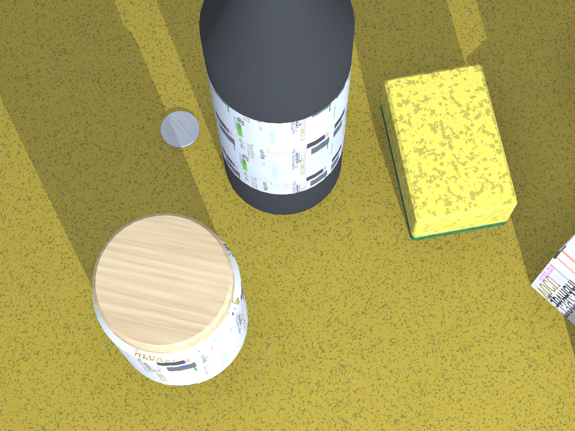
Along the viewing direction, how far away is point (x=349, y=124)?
28.1 inches.
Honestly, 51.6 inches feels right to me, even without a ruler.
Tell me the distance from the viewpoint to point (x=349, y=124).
28.1 inches.
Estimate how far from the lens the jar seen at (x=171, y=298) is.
22.5 inches.
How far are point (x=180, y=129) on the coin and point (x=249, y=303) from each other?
4.9 inches.
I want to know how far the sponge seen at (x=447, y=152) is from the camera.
26.2 inches.
